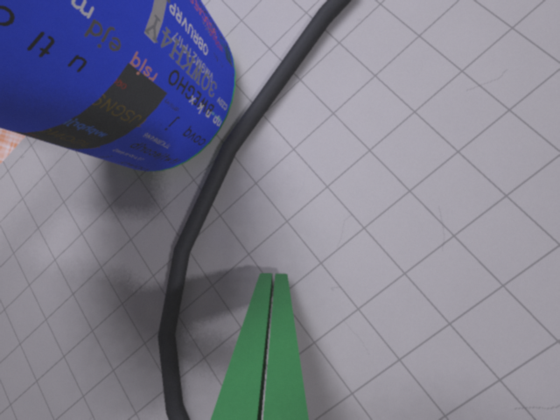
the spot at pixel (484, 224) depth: 79 mm
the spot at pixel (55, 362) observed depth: 114 mm
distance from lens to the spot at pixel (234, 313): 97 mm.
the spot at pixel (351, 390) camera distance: 85 mm
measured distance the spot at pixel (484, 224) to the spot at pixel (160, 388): 125 mm
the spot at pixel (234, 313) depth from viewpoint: 97 mm
